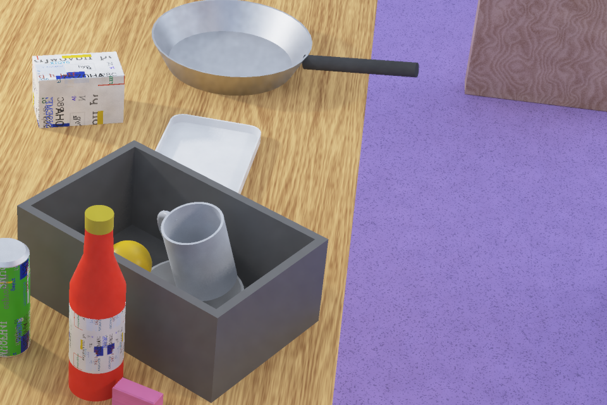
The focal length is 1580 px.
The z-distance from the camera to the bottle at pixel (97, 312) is 1.7 m.
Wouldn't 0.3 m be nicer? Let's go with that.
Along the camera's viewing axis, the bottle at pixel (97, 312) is 1.7 m out.
